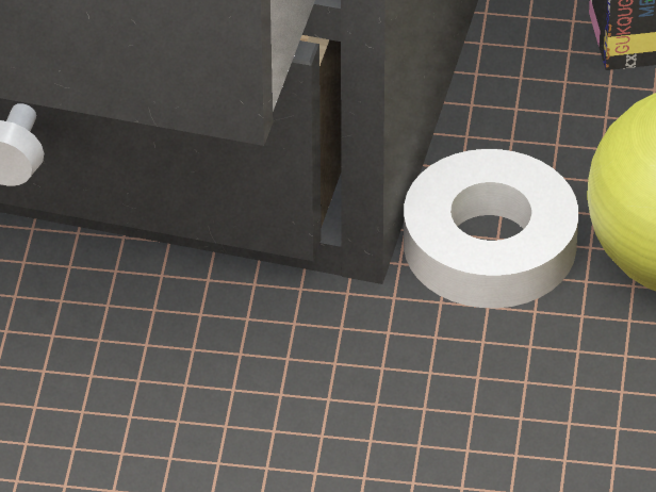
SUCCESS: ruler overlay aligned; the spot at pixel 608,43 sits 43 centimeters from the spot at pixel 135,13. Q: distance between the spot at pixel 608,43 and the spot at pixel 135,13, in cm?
43
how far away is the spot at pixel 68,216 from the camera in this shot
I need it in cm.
207
